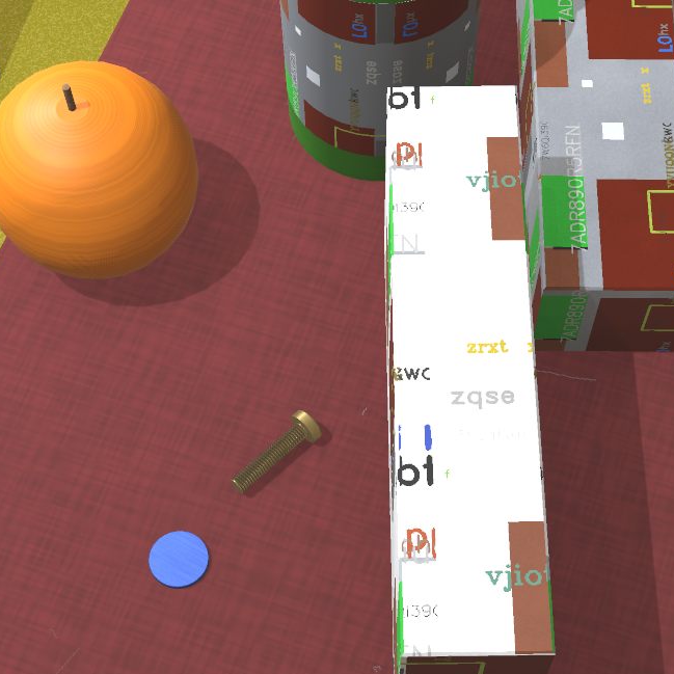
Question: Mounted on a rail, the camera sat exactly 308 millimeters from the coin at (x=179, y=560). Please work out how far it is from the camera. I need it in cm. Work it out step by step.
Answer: Distance from the camera = 30.8 cm (given)
Answer: 30.8 cm
